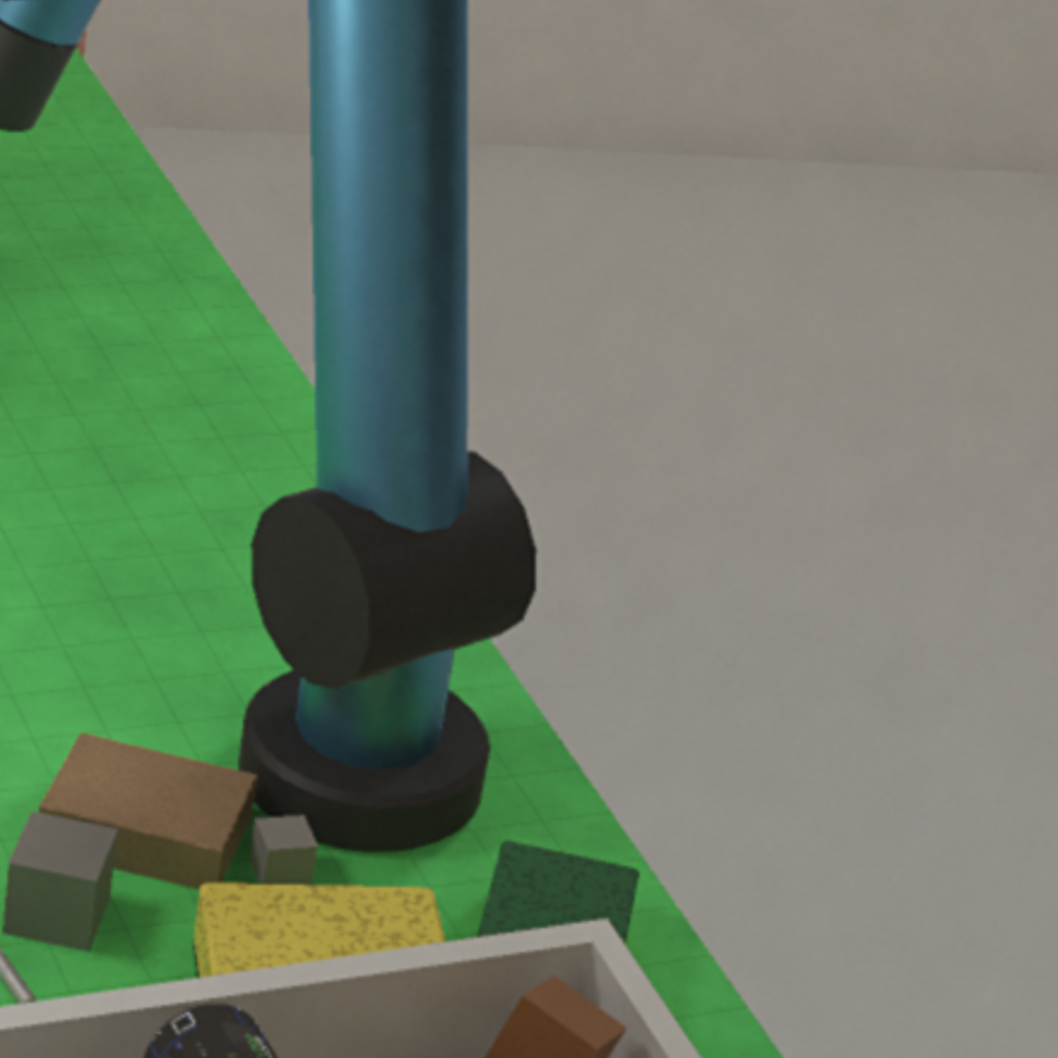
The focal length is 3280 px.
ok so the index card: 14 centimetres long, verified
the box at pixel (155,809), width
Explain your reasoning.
Distance from the camera ≈ 158.6 cm
Endpoints: (51, 788), (240, 835)
Span in the image = sqrt((240 - 51)^2 + (835 - 788)^2) = 195 px
True span = distance from the camera * span in the image / focal length = 158.6 * 195 / 3280 = 9.4 cm
